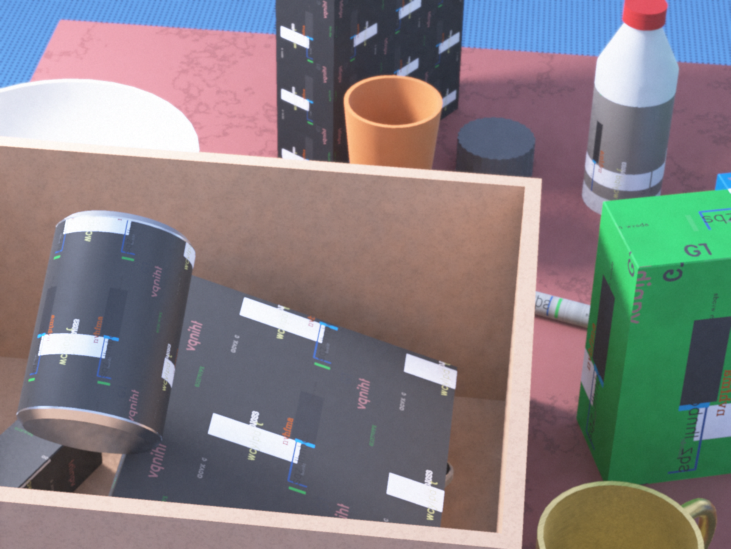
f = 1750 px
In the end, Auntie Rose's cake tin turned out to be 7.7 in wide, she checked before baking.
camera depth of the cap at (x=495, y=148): 51.6 in
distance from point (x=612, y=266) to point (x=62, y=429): 13.1 in
